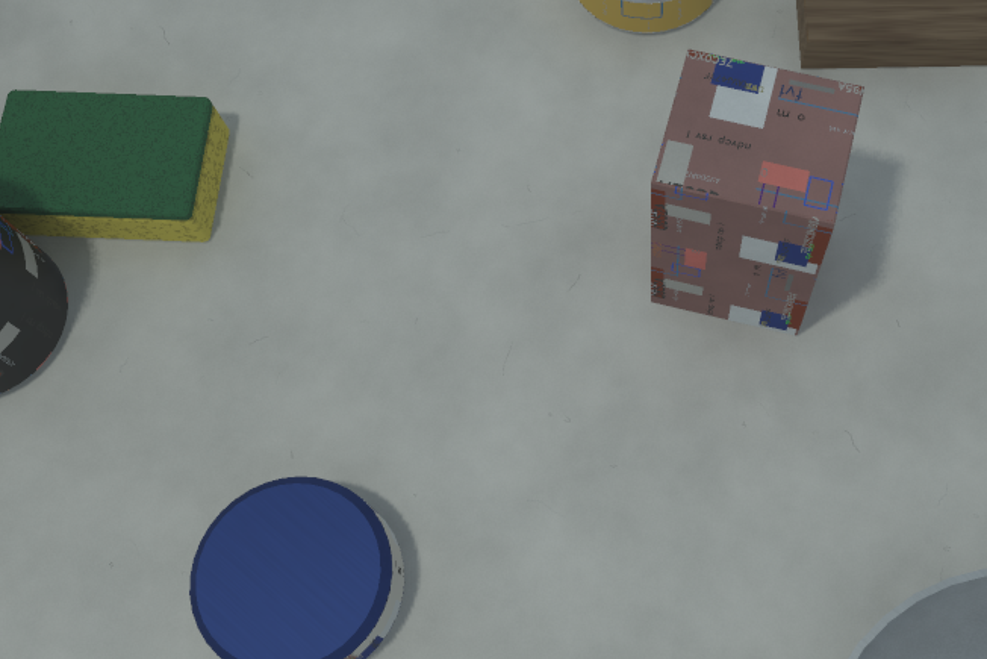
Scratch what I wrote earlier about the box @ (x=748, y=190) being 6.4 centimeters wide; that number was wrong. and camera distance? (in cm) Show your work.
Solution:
Real size ≈ 7.2 cm
Endpoints: (654, 170), (837, 212)
Size in pixels = √((837 - 654)² + (212 - 170)²) = 188 px
Focal length ≈ 1190 px
Depth = focal length · real size / size in pixels = 1190 · 7.2 / 188 = 45.6 cm
